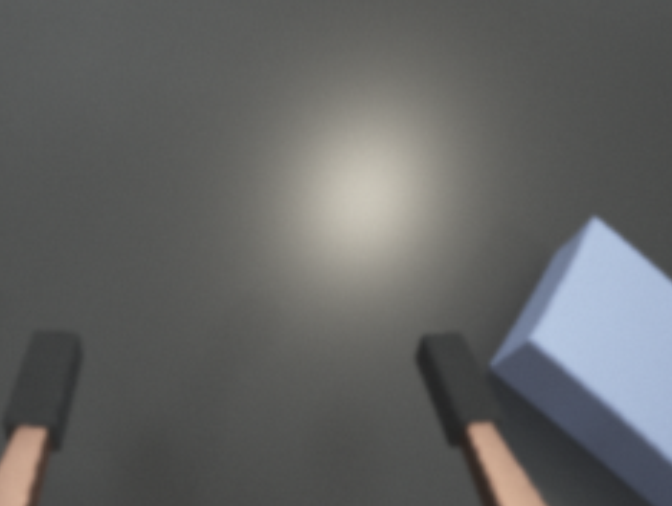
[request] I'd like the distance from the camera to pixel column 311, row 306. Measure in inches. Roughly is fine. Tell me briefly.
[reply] It's about 6 in away.
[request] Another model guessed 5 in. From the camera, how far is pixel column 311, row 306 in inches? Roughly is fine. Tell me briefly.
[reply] 6 in from the camera.
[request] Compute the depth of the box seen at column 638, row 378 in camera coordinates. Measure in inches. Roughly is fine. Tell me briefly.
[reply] Its depth is about 6 in.
